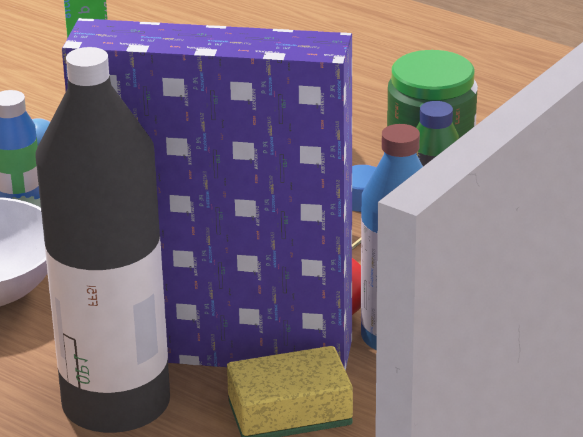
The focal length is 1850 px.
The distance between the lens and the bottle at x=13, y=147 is 1.72 m.
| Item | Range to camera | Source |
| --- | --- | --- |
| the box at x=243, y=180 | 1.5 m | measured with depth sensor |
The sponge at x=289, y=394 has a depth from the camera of 1.51 m.
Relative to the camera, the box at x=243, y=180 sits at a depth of 1.5 m.
